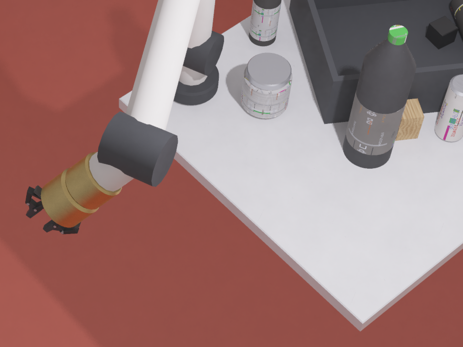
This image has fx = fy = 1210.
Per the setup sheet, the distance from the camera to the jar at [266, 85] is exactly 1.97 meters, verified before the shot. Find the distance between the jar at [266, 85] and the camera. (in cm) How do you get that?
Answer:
Distance from the camera ≈ 197.0 cm (your figure)
There's nothing to calculate: the depth is 197.0 cm.
